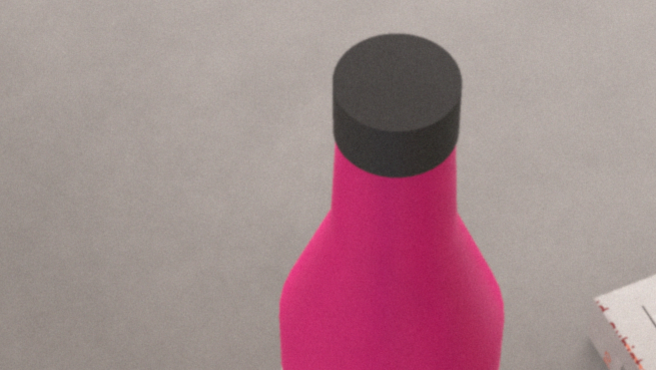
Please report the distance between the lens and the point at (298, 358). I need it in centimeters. 53.9 cm
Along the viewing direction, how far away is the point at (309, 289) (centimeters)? 52.9 cm
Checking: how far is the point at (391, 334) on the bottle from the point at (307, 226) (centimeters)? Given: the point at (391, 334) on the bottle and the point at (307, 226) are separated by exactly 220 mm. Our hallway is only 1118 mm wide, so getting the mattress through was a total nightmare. 22 cm
